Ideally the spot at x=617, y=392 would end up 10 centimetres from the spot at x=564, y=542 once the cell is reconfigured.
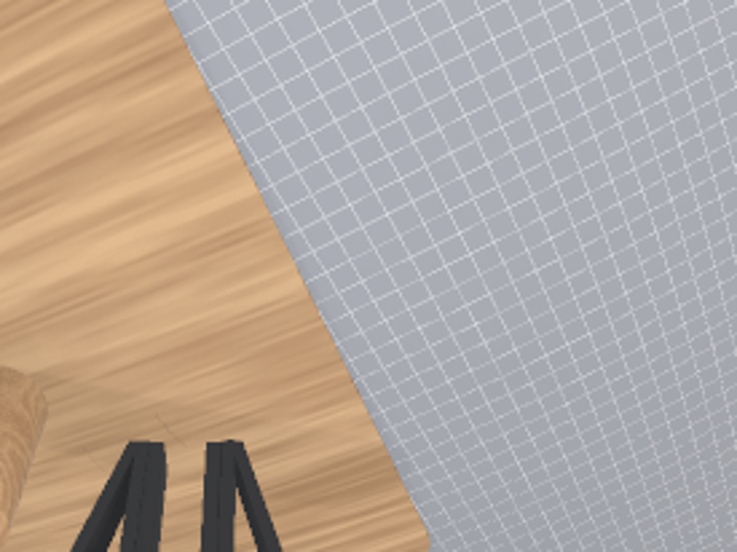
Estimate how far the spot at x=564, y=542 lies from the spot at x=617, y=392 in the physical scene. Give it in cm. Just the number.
7.8

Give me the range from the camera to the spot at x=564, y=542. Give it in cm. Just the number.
32.3

